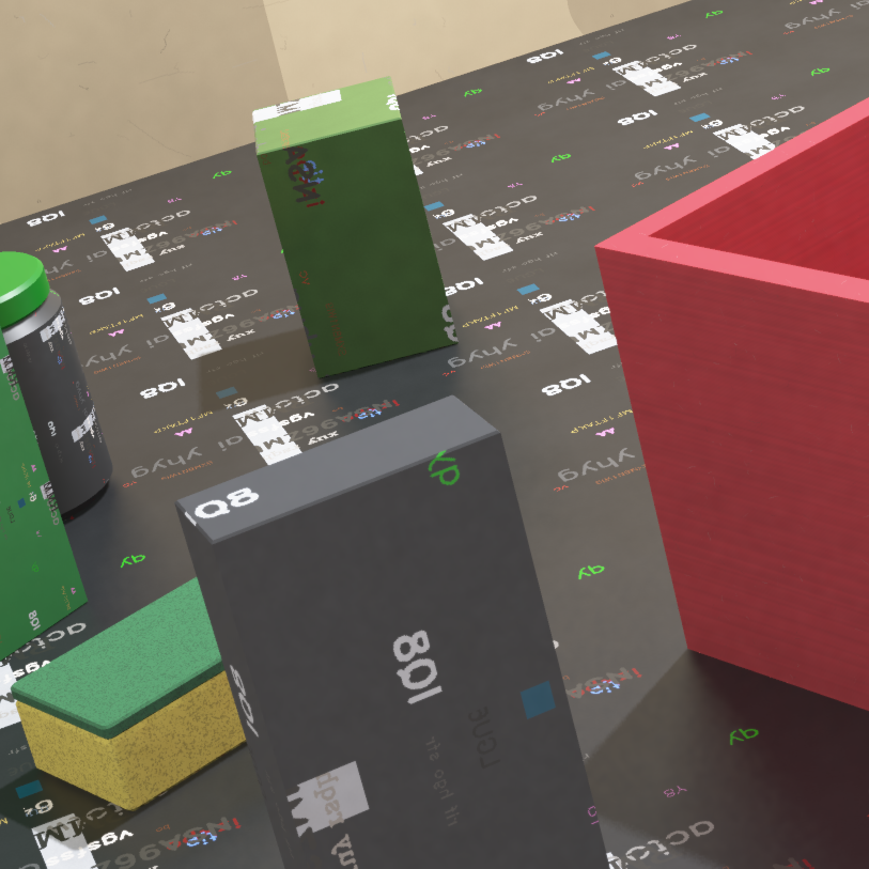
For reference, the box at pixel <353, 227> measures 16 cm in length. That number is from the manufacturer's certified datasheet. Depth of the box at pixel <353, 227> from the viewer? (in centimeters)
About 173.5 cm

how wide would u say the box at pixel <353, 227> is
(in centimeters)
About 8.3 cm

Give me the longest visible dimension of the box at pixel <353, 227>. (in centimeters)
16 cm

